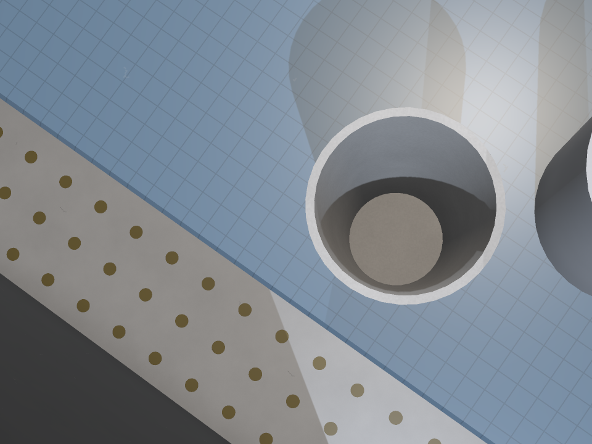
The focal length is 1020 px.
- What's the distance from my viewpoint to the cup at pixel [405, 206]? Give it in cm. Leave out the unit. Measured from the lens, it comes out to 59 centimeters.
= 59
